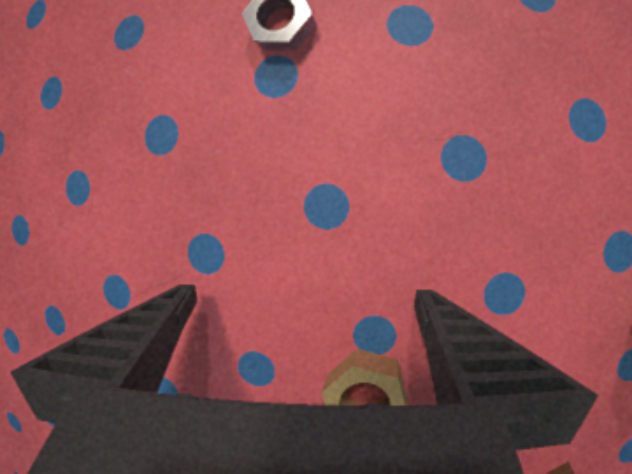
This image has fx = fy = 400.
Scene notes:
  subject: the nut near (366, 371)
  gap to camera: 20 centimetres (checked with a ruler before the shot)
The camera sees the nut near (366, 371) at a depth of 20 centimetres.
